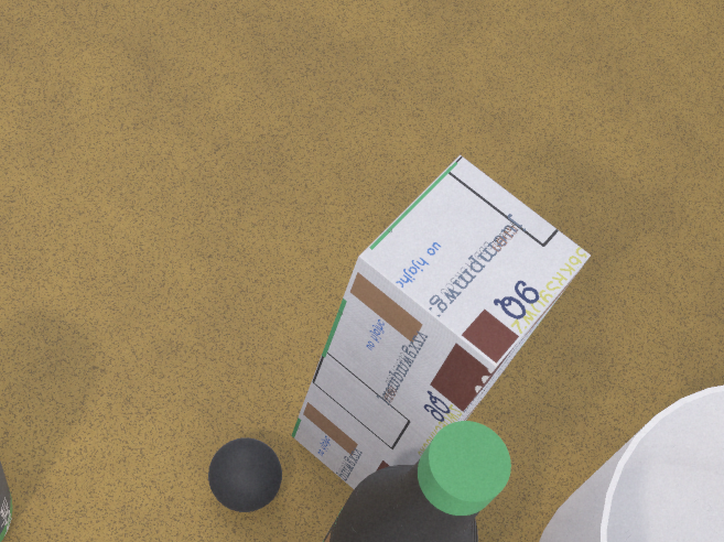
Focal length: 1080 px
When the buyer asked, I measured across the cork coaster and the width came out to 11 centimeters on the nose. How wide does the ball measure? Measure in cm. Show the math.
Depth ≈ 57.5 cm
Endpoints: (208, 474), (281, 474)
Size in pixels = 281 − 208 = 73 px
Physical size = depth × size in pixels ÷ focal length = 57.5 × 73 ÷ 1080 = 3.9 cm
